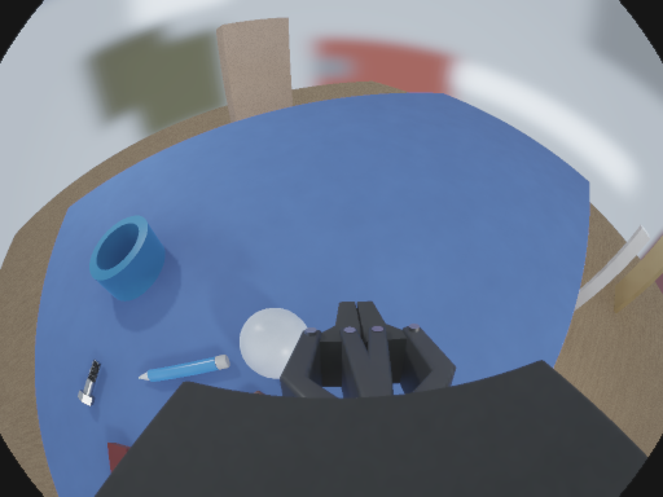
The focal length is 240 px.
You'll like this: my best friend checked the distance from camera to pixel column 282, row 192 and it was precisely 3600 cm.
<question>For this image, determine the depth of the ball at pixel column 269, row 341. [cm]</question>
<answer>14.6 cm</answer>
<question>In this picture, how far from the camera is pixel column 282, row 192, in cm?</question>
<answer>That 3600 cm doesn't fit this picture. I'd estimate 33.7 cm.</answer>
